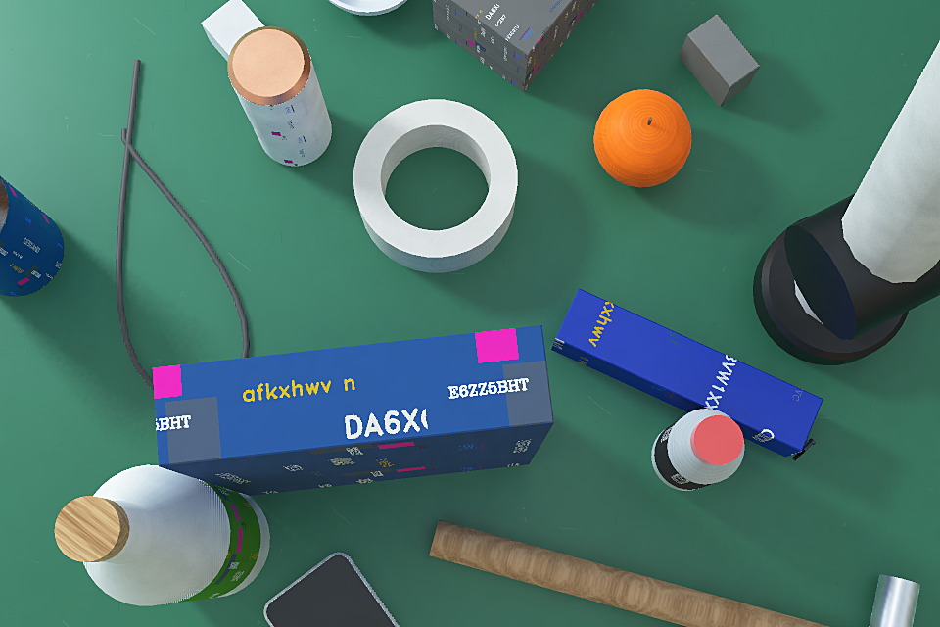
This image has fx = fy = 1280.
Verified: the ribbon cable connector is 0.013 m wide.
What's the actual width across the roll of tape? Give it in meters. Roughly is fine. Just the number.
0.11
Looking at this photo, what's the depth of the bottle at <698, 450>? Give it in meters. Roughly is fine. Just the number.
0.77
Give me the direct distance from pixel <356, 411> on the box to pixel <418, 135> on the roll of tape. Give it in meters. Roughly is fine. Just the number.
0.33
